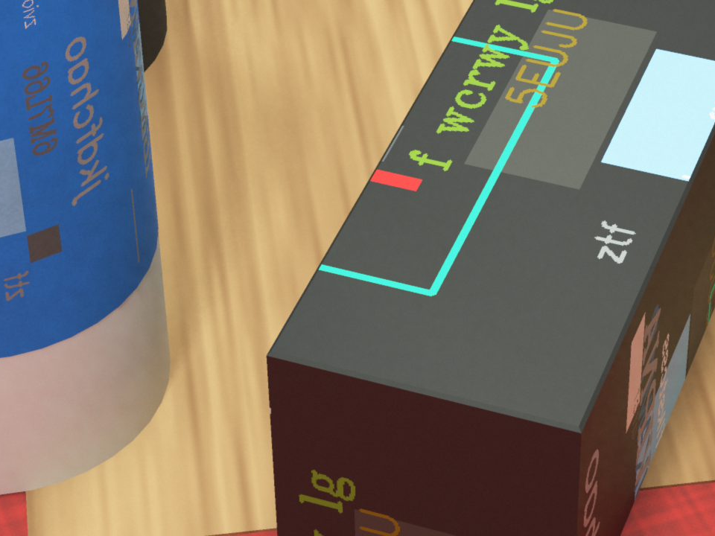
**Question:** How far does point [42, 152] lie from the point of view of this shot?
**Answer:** roughly 53.9 cm

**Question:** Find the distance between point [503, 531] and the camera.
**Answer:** roughly 54 cm

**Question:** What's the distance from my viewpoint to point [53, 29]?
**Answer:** roughly 52.4 cm

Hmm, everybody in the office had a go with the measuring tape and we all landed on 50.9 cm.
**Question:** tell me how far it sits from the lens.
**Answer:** 50.9 cm

